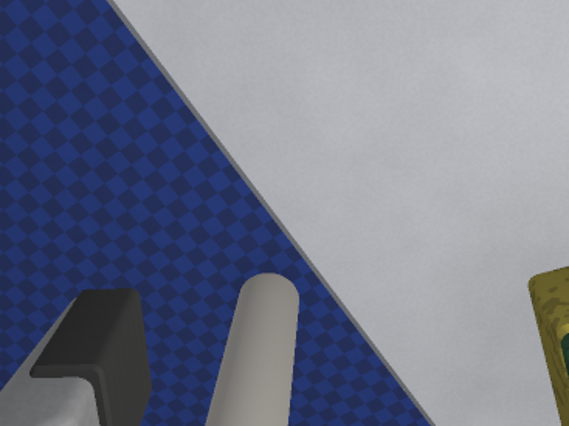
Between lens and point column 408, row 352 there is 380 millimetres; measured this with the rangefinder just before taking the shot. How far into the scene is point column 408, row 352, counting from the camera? 380 millimetres
